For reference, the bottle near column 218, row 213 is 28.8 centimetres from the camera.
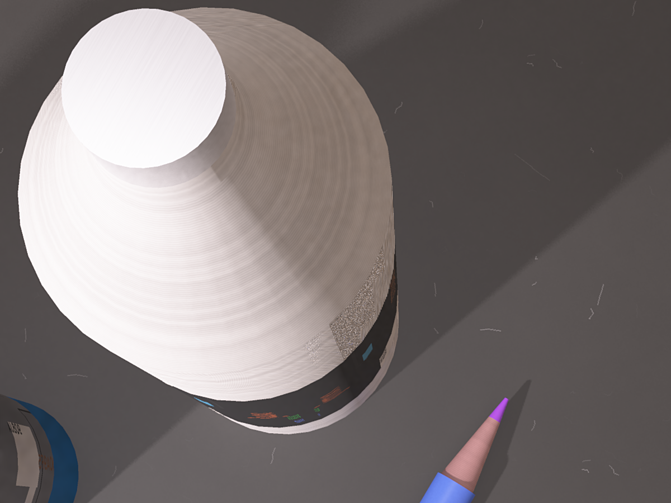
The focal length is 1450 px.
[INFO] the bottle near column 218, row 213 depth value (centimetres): 28.8
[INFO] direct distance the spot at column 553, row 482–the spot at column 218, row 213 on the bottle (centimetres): 29.5
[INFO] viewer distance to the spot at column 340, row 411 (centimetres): 52.3
